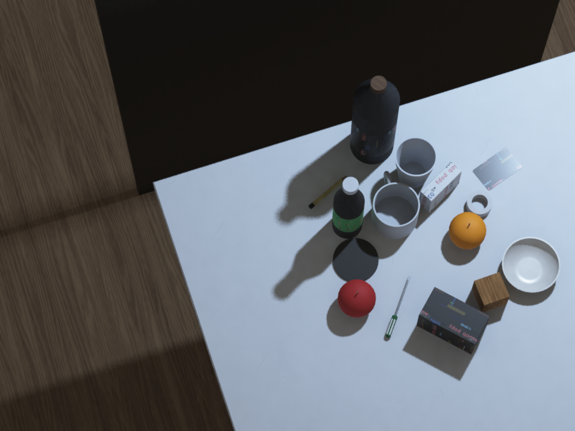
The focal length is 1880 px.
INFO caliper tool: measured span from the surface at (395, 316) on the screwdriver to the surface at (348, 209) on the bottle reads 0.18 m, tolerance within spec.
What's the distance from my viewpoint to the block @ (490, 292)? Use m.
2.69 m
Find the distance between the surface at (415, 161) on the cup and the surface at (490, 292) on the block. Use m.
0.24 m
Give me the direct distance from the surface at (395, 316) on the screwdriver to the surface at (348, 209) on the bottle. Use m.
0.18 m
